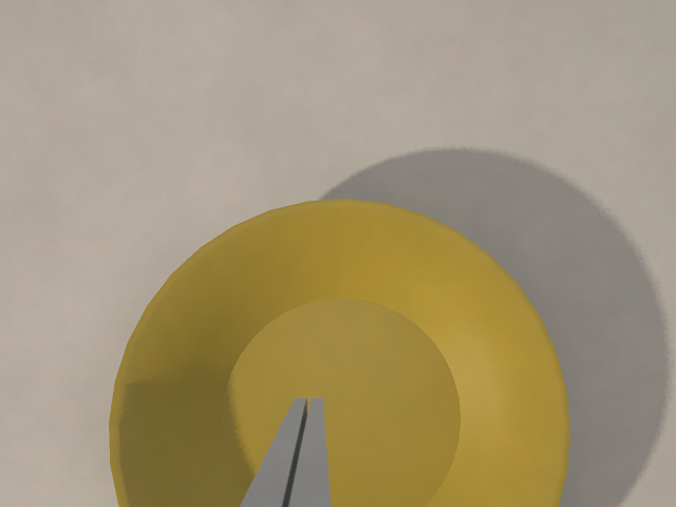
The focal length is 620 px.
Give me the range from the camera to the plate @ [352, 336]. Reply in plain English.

The distance between the lens and the plate @ [352, 336] is 22.6 cm.

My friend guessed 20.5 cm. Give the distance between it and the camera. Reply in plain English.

The depth of the plate @ [352, 336] is 22.6 cm.

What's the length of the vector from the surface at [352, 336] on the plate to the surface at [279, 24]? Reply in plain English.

Going straight from the surface at [352, 336] on the plate to the surface at [279, 24] covers 12.3 cm.

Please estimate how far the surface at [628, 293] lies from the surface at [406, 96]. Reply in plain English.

The vector from the surface at [628, 293] to the surface at [406, 96] has a length of 11.3 cm.

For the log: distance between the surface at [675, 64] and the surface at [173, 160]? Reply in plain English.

From the surface at [675, 64] to the surface at [173, 160] it is 19.7 cm.

